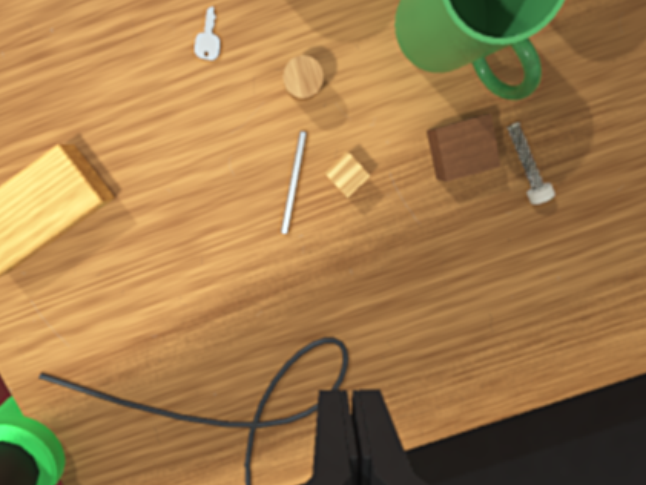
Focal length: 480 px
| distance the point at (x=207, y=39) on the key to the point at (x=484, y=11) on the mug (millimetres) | 213 |
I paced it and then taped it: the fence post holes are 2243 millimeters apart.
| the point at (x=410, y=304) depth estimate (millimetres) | 427 |
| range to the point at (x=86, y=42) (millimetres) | 366 |
